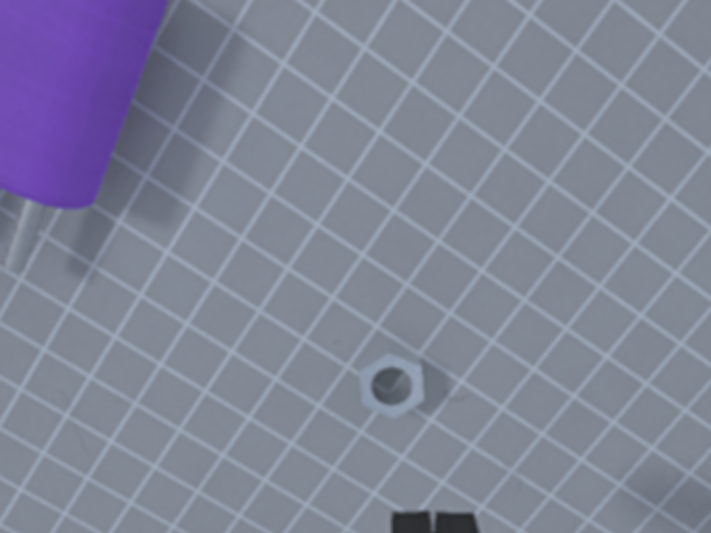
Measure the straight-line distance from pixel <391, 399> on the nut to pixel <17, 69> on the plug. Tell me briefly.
About 3.7 inches, straight-line.
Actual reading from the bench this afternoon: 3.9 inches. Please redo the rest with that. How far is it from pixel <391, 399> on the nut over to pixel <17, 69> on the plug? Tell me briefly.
That's given as 3.9 inches.
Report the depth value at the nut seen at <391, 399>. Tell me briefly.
It's 6.7 inches away.
